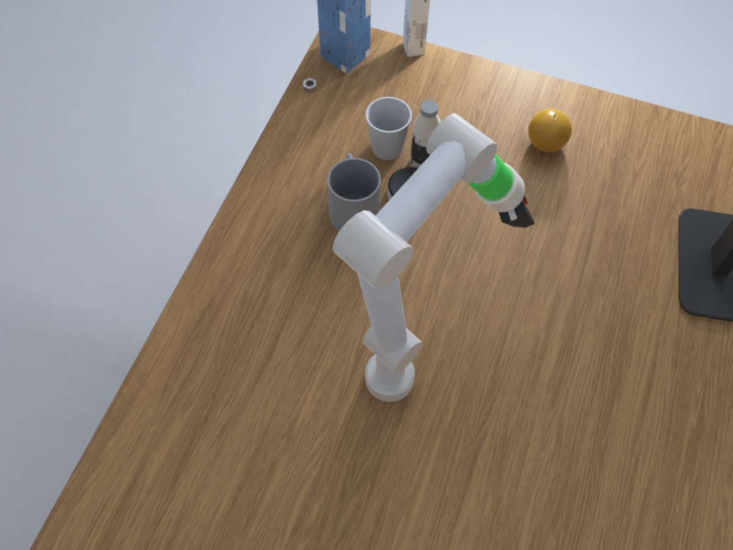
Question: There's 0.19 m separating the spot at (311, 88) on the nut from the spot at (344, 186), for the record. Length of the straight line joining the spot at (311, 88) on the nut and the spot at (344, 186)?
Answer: Straight-line distance, the spot at (311, 88) on the nut to the spot at (344, 186): 0.19 m.

